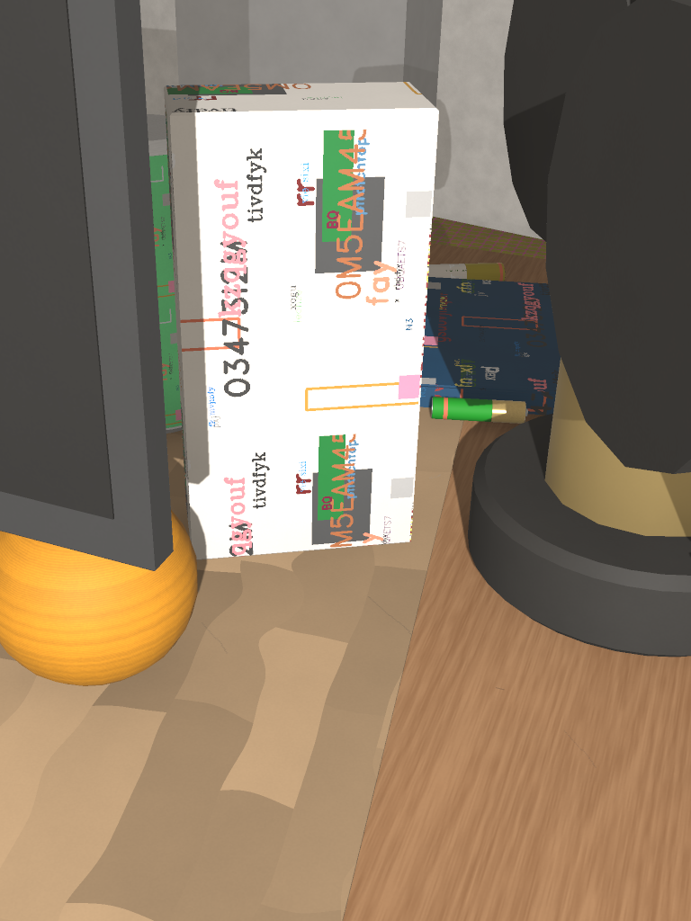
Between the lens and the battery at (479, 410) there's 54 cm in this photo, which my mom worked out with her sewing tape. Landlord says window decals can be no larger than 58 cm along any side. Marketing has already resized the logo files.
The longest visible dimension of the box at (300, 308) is 17.3 cm.
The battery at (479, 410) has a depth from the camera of 54 cm.
